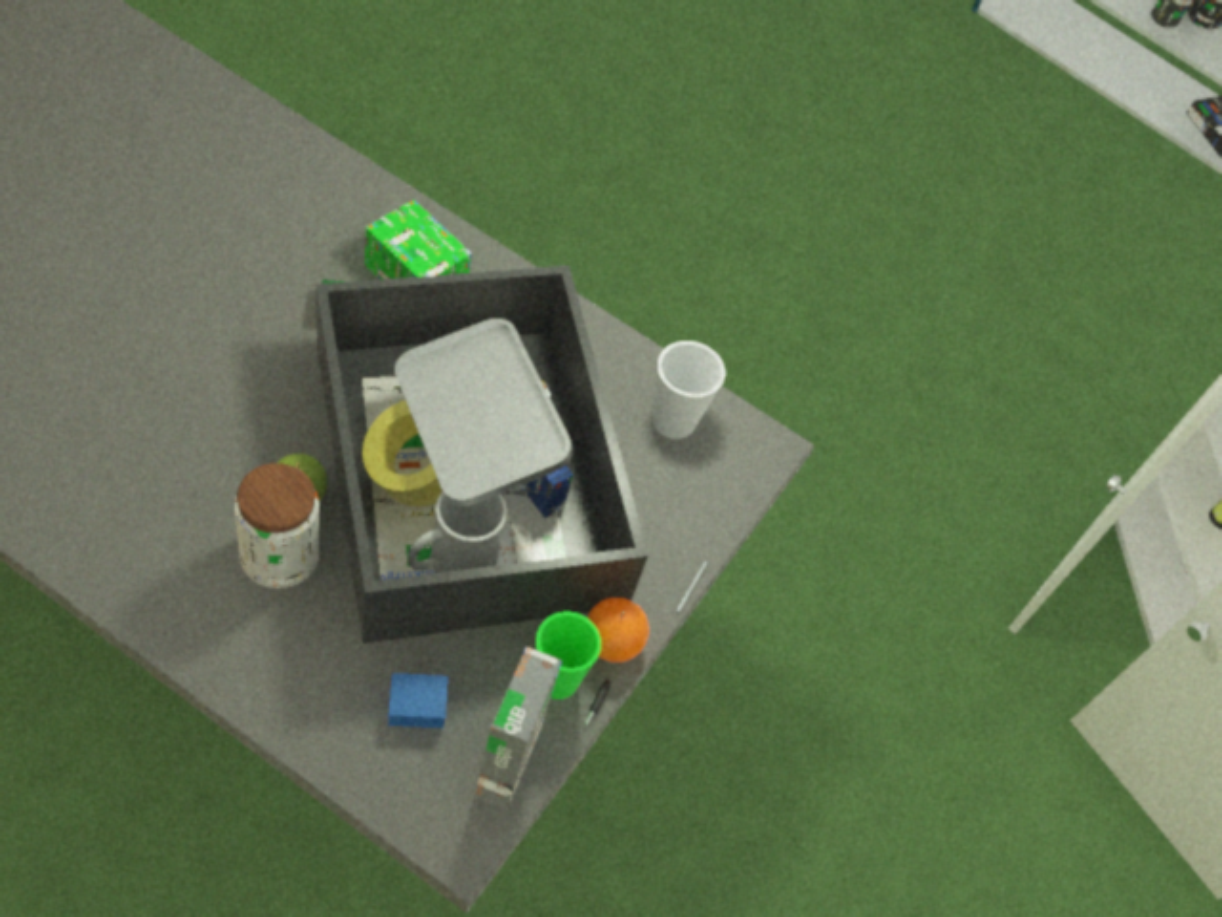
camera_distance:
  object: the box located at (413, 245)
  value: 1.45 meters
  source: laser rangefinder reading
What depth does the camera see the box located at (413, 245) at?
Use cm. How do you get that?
Distance ≈ 145.0 cm (given)
Answer: 145.0 cm
